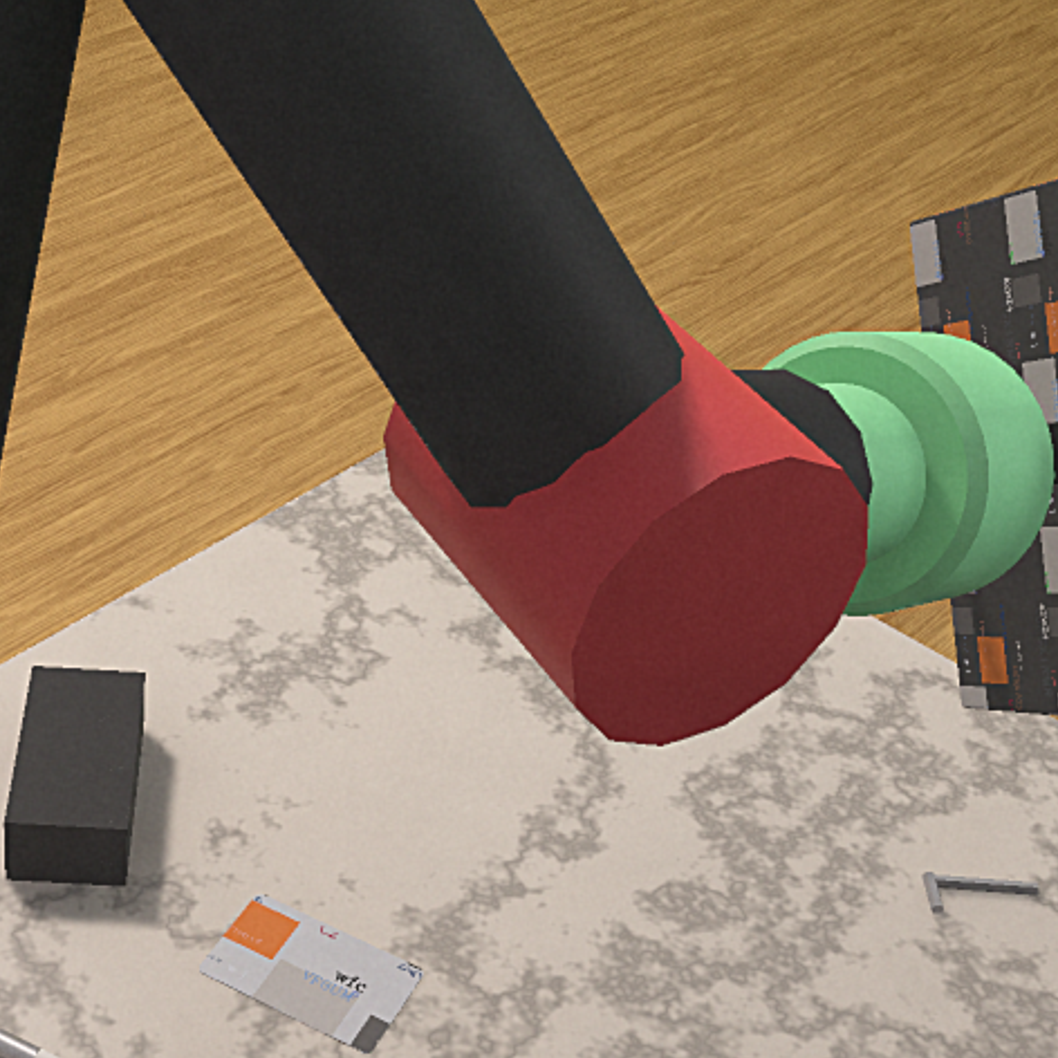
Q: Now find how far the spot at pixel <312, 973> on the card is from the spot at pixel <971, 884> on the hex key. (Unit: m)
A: 0.319 m
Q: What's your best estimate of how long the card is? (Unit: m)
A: 0.084 m
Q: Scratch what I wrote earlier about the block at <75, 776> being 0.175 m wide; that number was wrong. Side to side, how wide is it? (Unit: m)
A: 0.055 m
